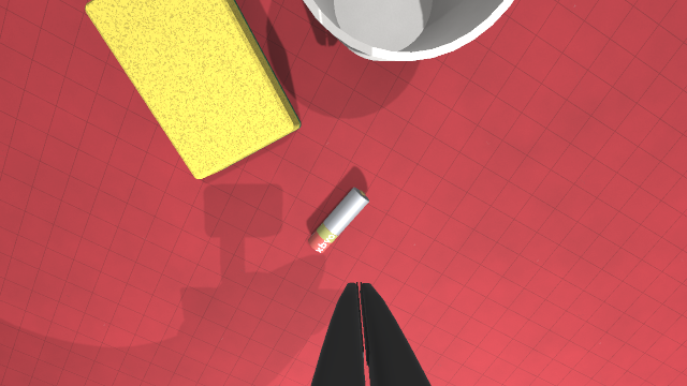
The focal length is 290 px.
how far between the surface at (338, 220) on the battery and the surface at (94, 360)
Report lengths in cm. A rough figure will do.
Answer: As the crow flies, the surface at (338, 220) on the battery to the surface at (94, 360) is 24 cm.
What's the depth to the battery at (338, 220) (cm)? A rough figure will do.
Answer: Along the camera's viewing axis, the battery at (338, 220) is 20 cm out.
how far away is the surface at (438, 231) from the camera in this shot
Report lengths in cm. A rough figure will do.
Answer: The z-distance from the camera to the surface at (438, 231) is 21 cm.
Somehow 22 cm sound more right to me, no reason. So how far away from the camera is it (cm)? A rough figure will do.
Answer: The camera sees the surface at (438, 231) at a depth of 21 cm.
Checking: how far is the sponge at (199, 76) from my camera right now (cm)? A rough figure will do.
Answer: The range from the camera to the sponge at (199, 76) is 15 cm.
